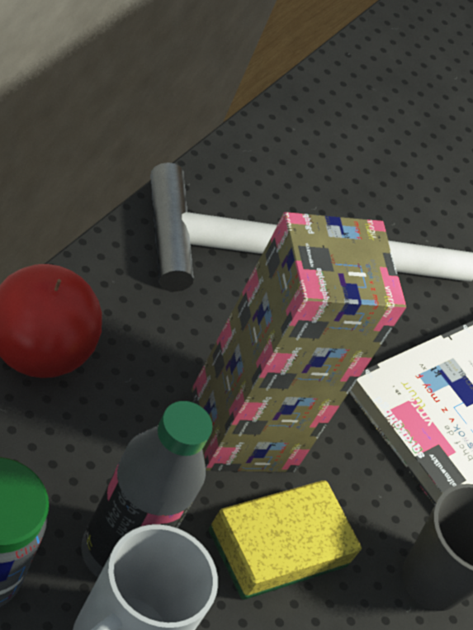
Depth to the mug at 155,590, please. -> Roughly 92.7 cm
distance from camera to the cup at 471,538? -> Roughly 102 cm
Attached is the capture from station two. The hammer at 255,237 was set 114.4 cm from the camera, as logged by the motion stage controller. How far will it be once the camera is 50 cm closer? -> 64.4 cm
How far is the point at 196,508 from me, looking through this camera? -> Roughly 100.3 cm
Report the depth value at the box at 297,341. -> Roughly 90.5 cm
